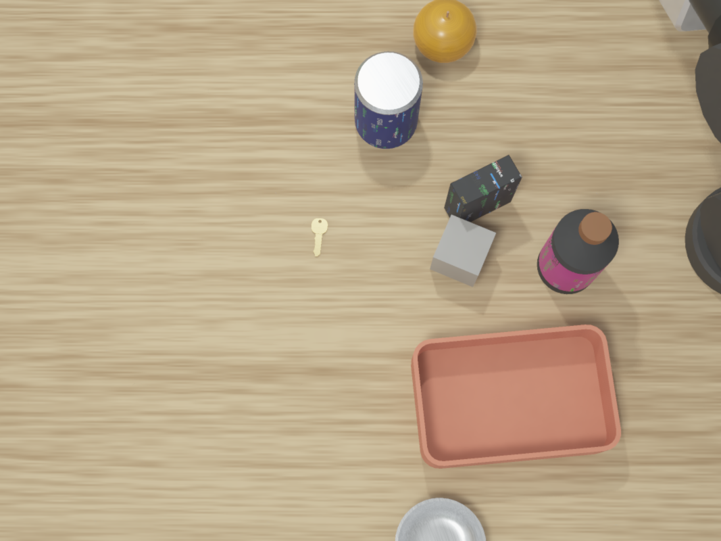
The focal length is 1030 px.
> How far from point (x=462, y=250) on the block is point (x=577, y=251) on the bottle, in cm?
13 centimeters.
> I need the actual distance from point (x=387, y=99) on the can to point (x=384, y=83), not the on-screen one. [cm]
2 centimeters.
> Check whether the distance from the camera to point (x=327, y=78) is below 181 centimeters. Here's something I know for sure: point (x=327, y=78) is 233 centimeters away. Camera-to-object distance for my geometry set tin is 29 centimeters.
No.
